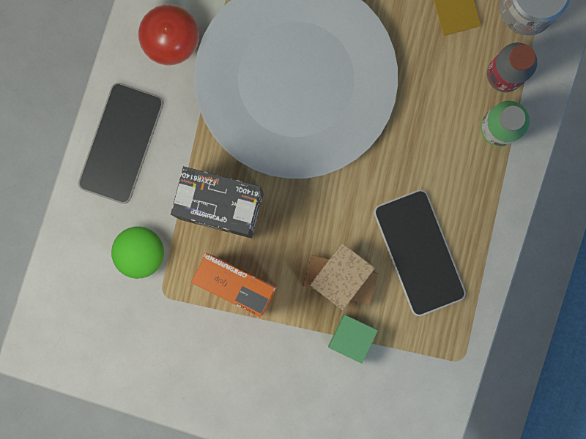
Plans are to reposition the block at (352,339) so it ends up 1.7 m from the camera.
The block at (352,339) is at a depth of 1.87 m.
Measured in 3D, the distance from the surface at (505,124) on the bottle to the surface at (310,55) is 0.28 m.
